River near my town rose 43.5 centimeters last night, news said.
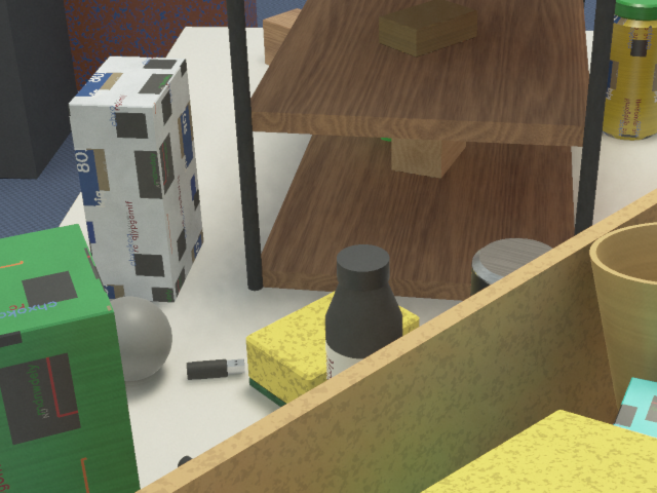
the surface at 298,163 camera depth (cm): 104.1
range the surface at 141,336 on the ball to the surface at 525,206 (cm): 35.7
